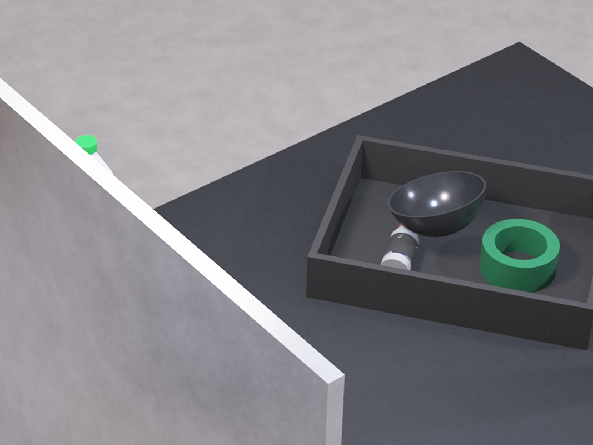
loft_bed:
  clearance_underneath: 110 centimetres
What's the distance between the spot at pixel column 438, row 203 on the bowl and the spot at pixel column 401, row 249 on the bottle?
I'd say 12 centimetres.
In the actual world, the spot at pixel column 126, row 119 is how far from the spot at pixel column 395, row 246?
Roughly 191 centimetres.
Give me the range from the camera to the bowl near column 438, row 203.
Depth: 264 centimetres.
